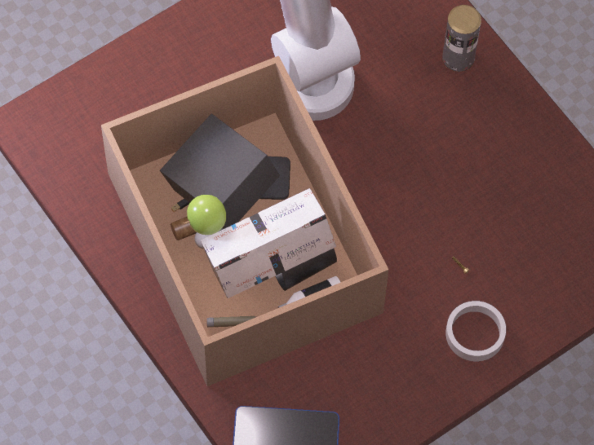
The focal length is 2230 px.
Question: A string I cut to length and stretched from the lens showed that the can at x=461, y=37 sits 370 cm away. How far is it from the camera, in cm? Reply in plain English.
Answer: 370 cm, going by the figure you gave.

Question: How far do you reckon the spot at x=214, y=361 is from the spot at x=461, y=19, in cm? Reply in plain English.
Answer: It comes to 72 cm.

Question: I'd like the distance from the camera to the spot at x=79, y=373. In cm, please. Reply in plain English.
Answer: Depth: 438 cm.

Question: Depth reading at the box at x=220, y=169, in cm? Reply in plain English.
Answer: The camera is 359 cm from the box at x=220, y=169.

